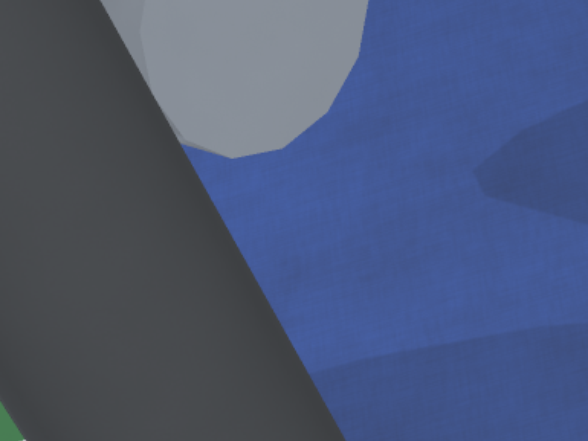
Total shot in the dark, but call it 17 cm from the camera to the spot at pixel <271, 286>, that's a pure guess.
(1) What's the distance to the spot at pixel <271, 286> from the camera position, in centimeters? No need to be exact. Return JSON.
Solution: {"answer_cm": 134}
